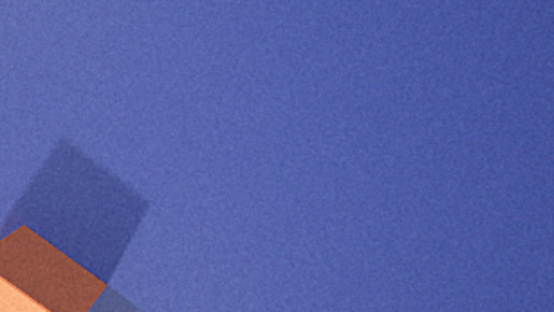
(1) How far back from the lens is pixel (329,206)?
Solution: ~27.8 cm
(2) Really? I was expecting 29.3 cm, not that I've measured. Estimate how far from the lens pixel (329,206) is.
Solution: ~27.8 cm
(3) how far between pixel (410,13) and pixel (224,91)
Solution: ~8.6 cm
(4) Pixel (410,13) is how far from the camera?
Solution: ~26.4 cm
